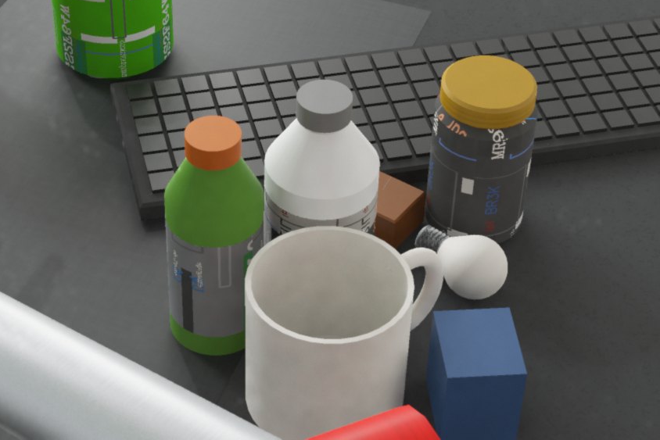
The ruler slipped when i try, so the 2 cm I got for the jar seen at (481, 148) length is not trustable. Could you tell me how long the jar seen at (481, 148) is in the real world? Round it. 11 cm
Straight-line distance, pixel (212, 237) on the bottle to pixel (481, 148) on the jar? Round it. 18 cm
